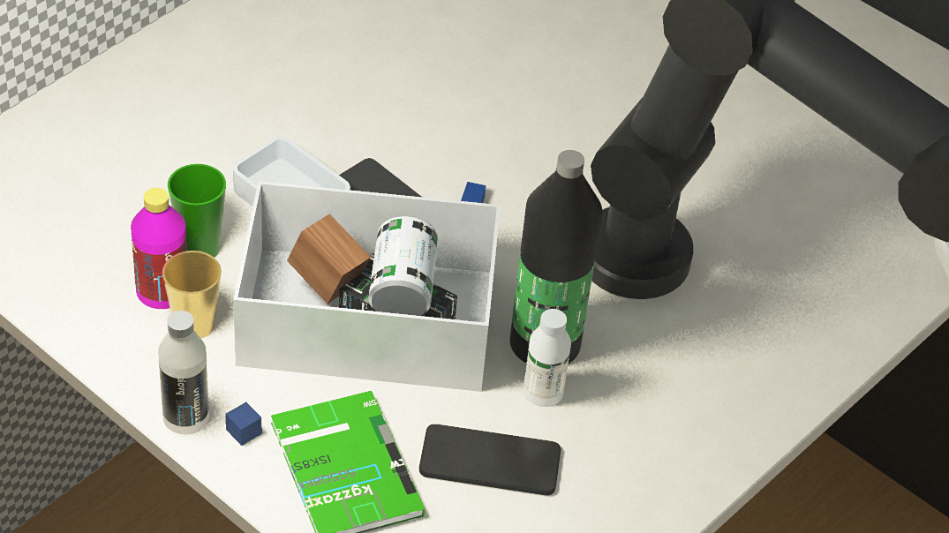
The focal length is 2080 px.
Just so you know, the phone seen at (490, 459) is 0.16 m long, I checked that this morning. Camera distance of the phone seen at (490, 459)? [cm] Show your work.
Real size ≈ 16.0 cm (your figure)
Endpoints: (422, 449), (557, 469)
Apparent size = √((557 - 422)² + (469 - 449)²) = 136 px
Depth = focal length × real size / apparent size = 2080 × 16.0 / 136 = 244.7 cm
